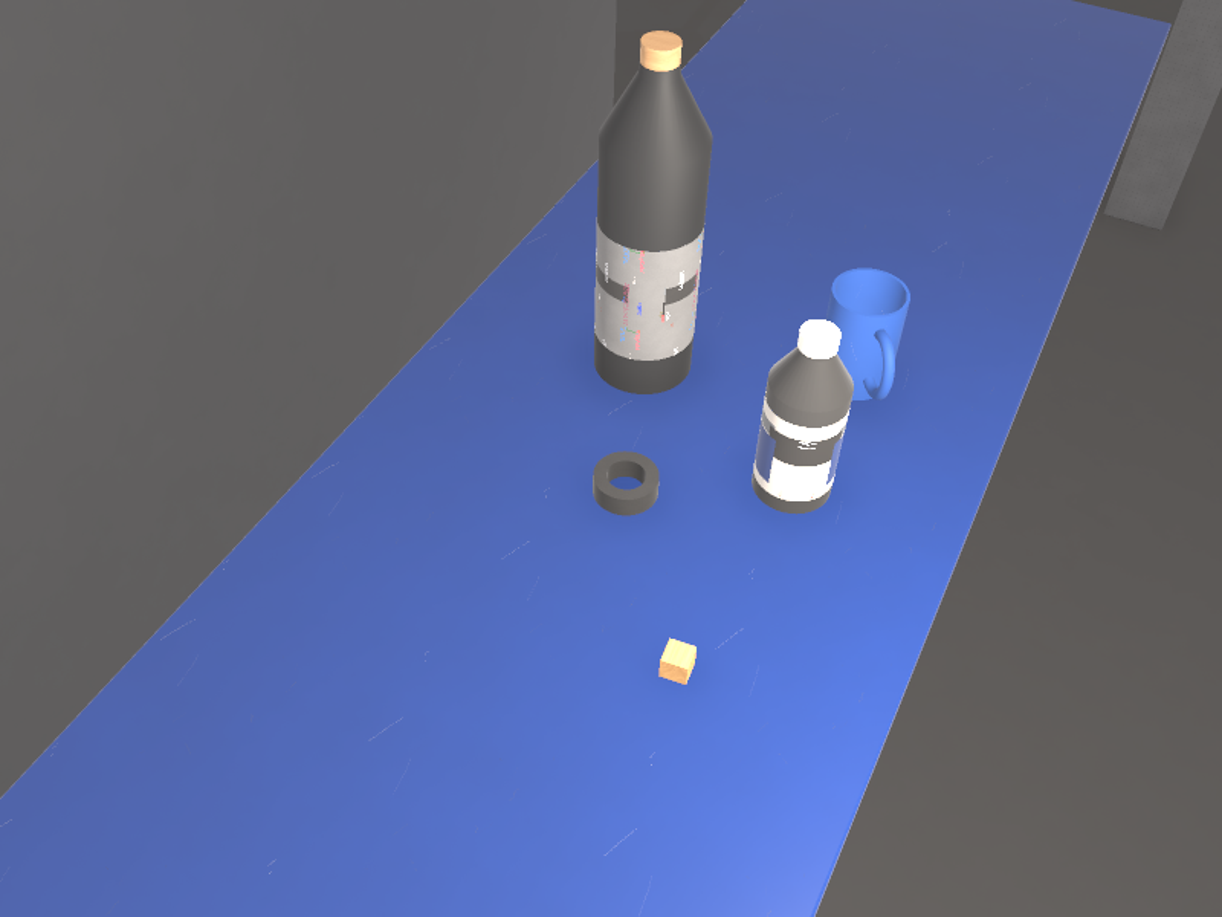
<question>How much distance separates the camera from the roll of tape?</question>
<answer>99.1 centimeters</answer>
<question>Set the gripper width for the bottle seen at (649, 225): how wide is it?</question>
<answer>8.4 centimeters</answer>
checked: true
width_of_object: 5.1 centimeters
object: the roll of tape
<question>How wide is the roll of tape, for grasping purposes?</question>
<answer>5.1 centimeters</answer>
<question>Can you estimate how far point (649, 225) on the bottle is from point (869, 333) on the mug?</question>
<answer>21.4 centimeters</answer>
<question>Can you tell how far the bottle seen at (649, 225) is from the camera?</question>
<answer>96.3 centimeters</answer>
